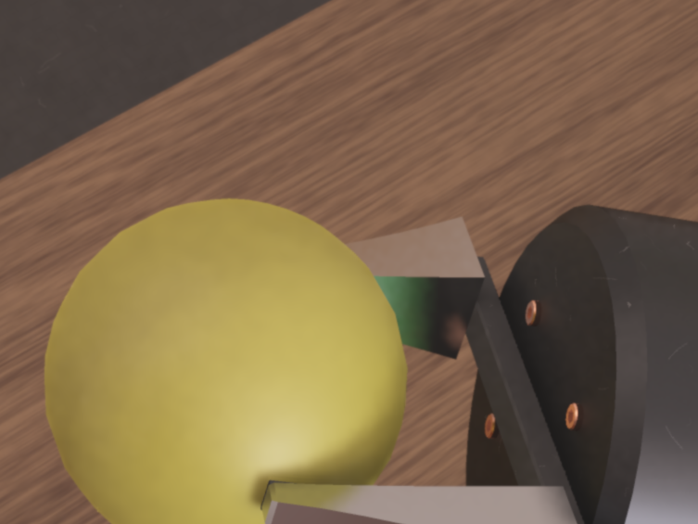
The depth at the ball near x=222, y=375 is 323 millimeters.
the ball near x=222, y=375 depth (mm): 323
